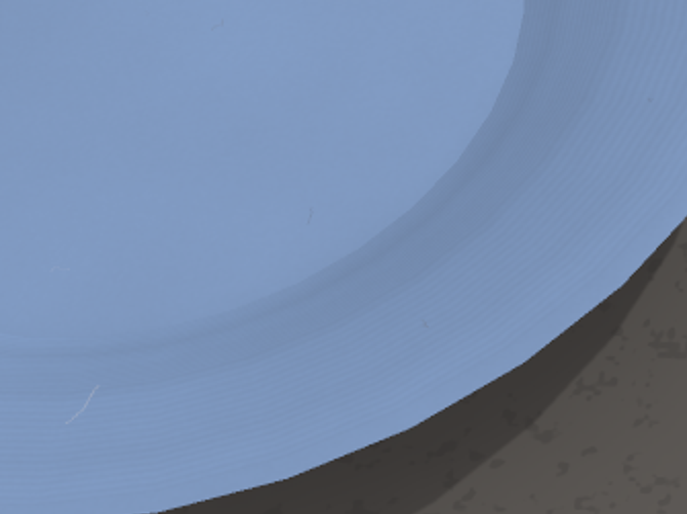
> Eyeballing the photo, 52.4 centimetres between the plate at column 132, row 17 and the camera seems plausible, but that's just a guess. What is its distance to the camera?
Seen from the camera, the plate at column 132, row 17 lies at a depth of 68 centimetres.
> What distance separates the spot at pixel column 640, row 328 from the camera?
The scene depth at the spot at pixel column 640, row 328 is 63.4 centimetres.
